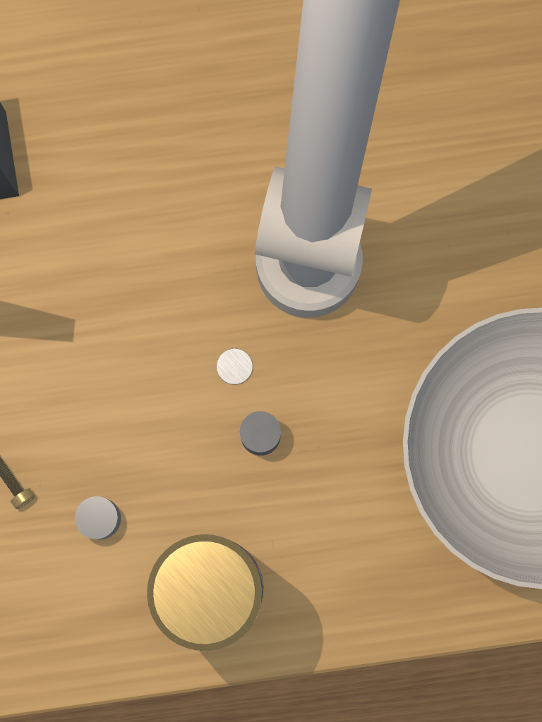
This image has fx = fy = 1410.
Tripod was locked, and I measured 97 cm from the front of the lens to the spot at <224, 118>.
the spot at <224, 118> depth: 97 cm
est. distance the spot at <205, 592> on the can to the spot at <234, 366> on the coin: 19.1 cm
